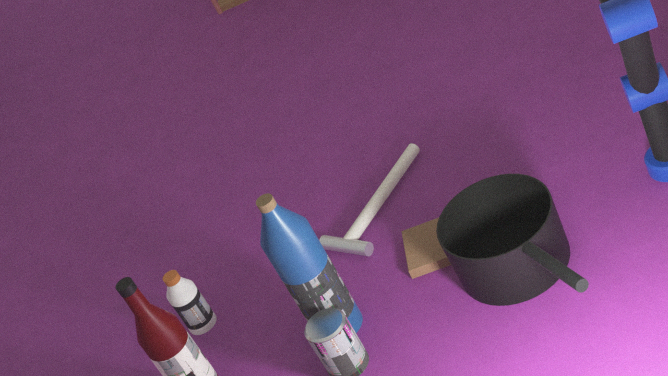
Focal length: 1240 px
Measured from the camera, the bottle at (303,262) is 2.03 meters away.
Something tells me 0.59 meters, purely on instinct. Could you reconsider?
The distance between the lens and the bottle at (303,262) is 2.03 meters.
